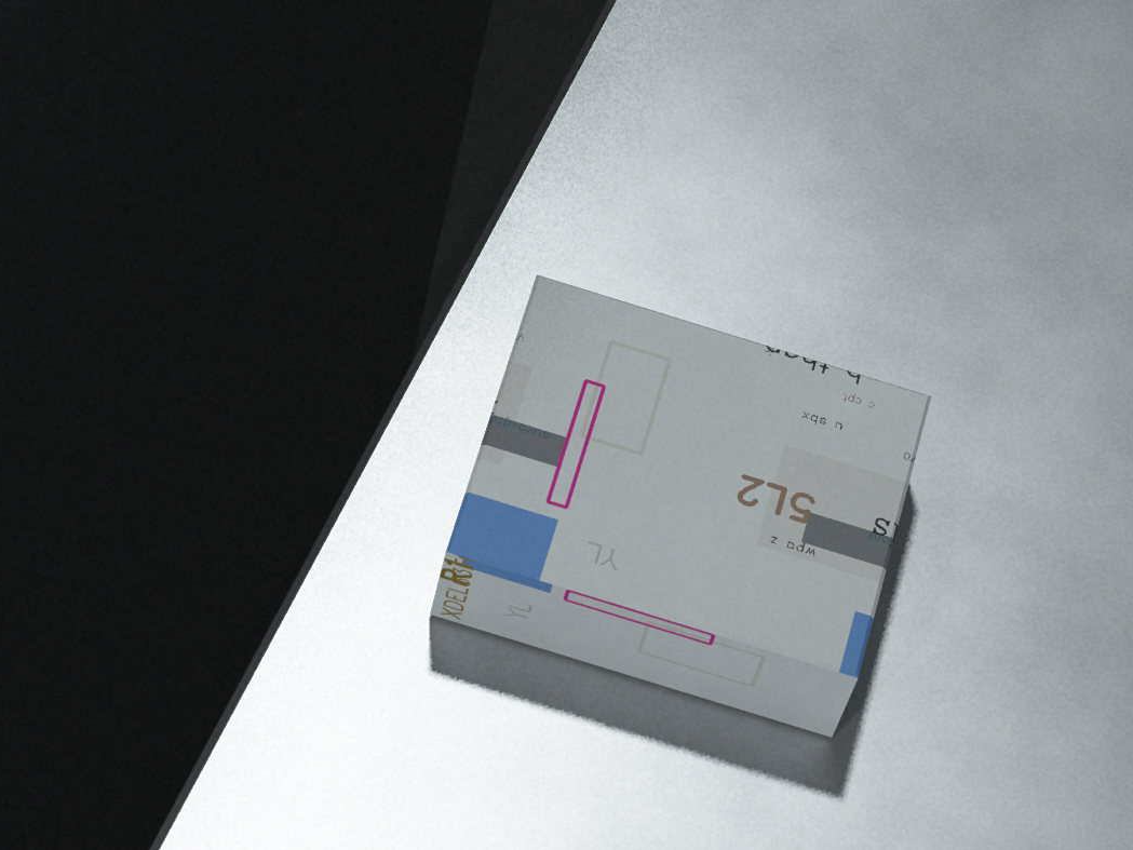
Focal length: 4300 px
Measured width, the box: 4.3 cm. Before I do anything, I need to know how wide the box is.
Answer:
I'll go with the given 4.3 cm.
